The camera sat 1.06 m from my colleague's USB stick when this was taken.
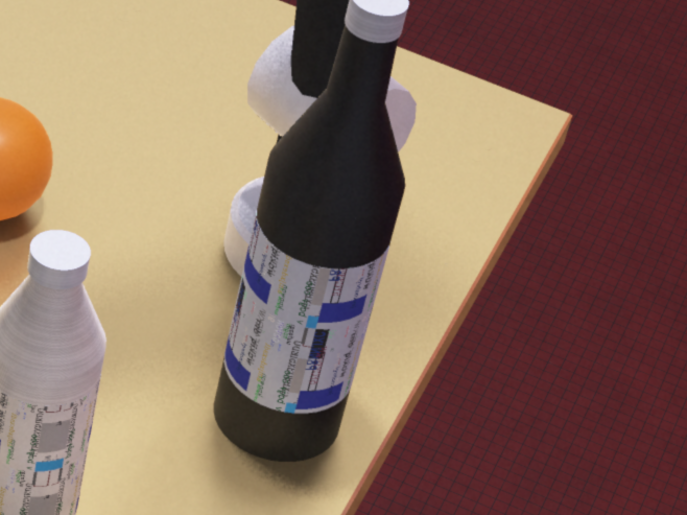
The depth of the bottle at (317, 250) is 1.25 m.
